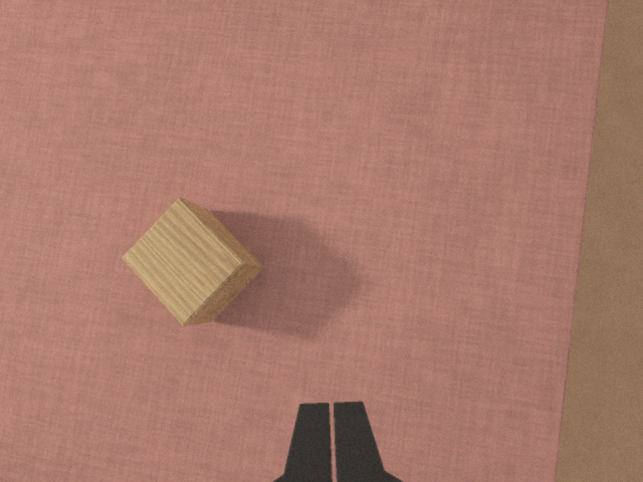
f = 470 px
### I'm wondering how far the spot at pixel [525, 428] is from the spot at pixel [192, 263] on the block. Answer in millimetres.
Approximately 224 mm

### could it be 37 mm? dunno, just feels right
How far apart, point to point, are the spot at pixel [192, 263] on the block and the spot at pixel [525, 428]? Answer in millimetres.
Approximately 224 mm

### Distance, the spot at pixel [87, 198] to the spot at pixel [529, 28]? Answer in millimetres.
Approximately 329 mm

